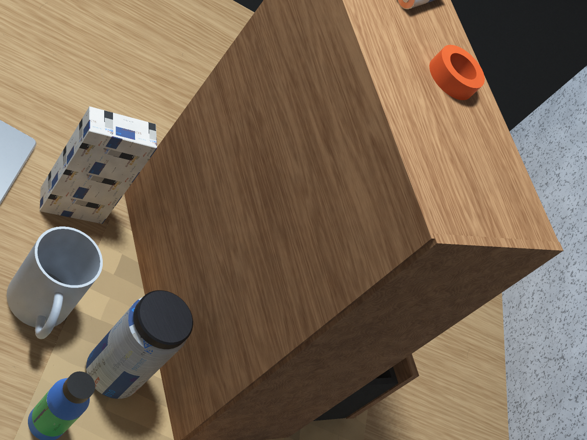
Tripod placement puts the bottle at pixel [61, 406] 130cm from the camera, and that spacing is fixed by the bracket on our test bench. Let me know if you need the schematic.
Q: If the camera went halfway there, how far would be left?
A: 65cm
